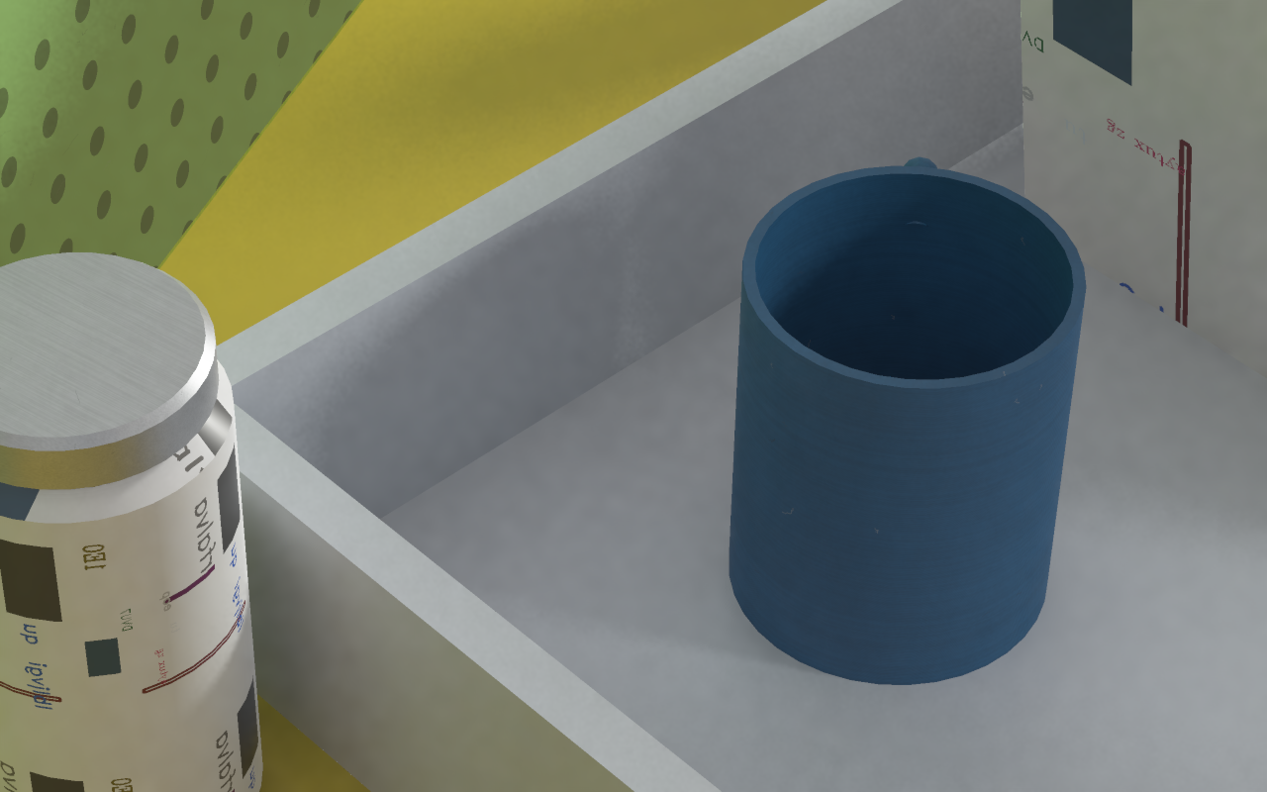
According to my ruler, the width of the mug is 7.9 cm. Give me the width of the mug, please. 7.9 cm
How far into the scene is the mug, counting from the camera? approx. 83.9 cm
